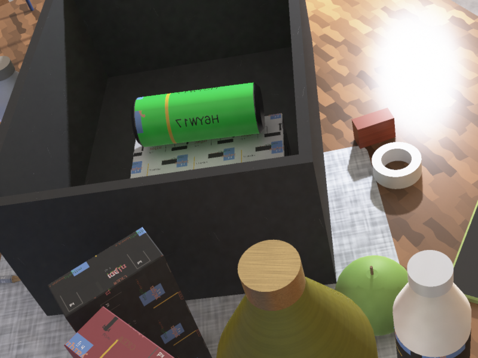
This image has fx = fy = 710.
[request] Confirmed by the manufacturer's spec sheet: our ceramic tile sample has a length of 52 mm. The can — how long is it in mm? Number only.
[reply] 136
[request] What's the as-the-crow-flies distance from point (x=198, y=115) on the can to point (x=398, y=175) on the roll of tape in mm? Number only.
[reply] 217
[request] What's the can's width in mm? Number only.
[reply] 52
